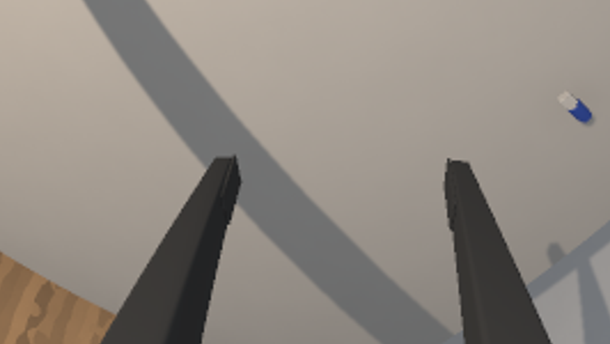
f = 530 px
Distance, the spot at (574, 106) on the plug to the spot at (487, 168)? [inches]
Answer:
Around 4.1 inches, point to point.
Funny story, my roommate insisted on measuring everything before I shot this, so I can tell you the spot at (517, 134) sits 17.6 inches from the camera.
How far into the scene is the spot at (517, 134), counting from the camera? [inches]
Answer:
It's 17.6 inches away.
